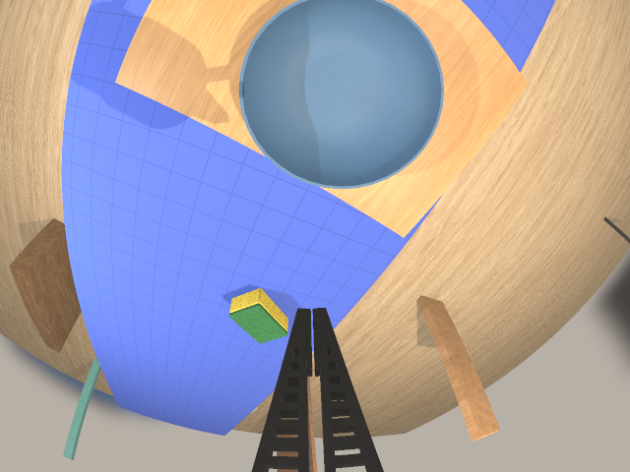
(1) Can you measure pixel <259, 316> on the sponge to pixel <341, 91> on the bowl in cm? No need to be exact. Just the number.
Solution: 31
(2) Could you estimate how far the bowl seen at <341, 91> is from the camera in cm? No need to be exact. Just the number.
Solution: 24
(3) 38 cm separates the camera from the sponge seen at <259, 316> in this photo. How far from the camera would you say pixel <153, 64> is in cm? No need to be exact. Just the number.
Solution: 21
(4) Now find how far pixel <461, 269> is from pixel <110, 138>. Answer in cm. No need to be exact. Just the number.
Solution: 185
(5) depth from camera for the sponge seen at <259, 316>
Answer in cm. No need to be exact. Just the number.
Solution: 38
